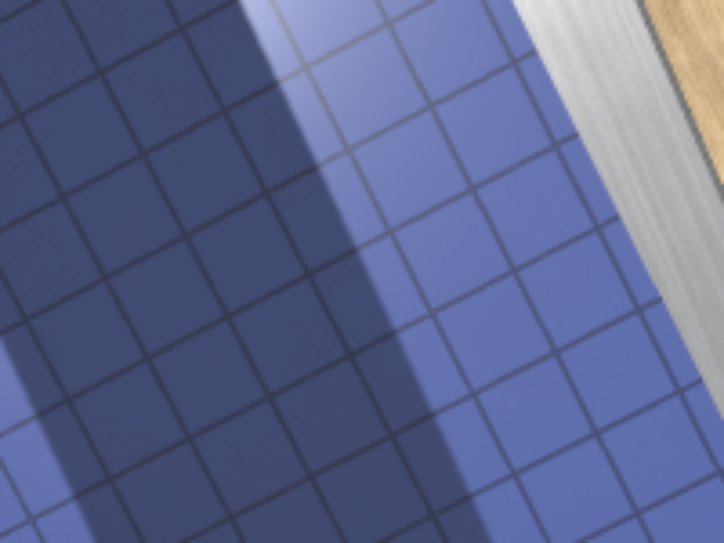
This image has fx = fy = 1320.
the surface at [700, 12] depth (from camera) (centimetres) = 112
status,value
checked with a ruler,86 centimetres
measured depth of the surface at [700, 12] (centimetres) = 86
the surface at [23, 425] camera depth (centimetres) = 16.8
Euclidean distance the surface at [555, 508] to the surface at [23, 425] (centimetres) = 7.1
